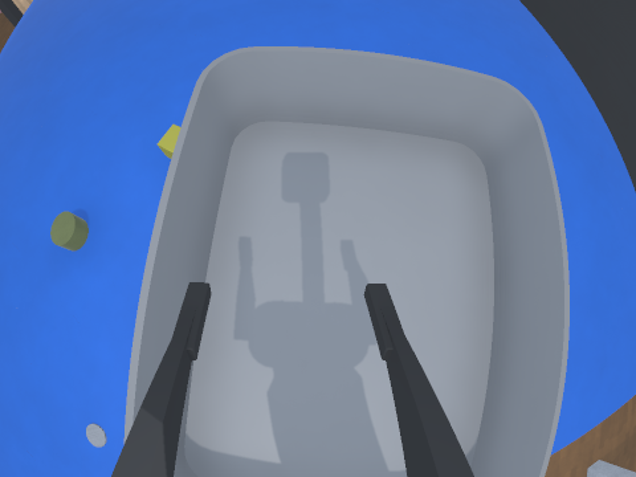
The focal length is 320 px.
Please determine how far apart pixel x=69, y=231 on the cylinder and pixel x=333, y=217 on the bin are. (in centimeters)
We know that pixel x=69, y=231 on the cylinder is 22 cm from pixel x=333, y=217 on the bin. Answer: 22 cm
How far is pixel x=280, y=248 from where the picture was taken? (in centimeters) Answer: 23 cm
